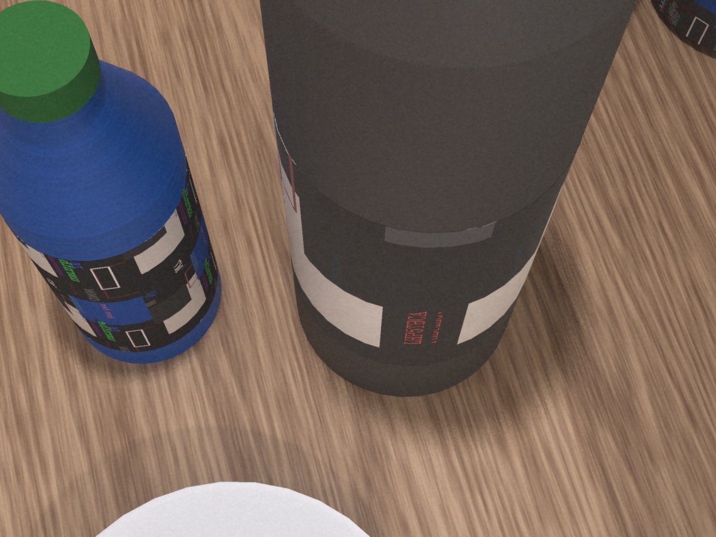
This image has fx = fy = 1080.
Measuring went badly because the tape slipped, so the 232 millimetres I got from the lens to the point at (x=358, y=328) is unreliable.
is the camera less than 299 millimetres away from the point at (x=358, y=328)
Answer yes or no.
no
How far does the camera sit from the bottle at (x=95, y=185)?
309 millimetres
